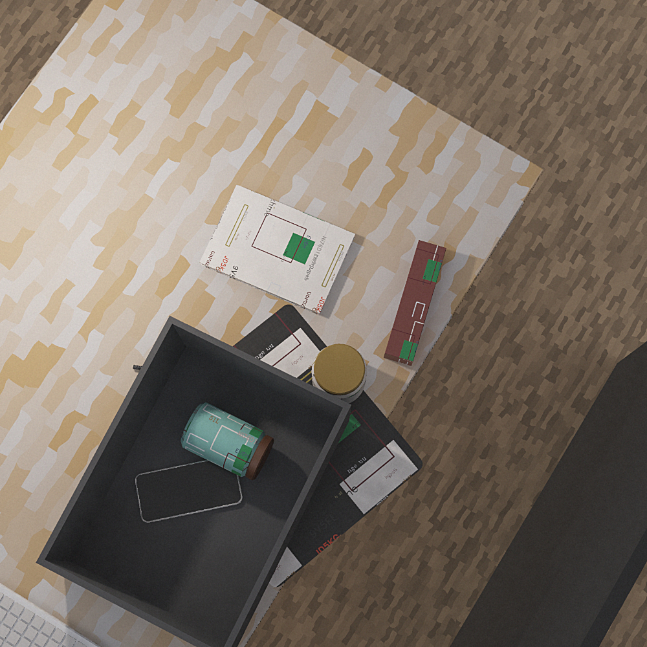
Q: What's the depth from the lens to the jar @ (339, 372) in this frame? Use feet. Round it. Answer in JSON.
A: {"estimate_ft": 6}
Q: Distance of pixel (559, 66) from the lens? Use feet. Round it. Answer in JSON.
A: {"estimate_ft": 9}
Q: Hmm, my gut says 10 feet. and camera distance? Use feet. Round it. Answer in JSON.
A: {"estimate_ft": 9}
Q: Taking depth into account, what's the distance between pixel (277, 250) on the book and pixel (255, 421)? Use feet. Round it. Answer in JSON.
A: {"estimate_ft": 1}
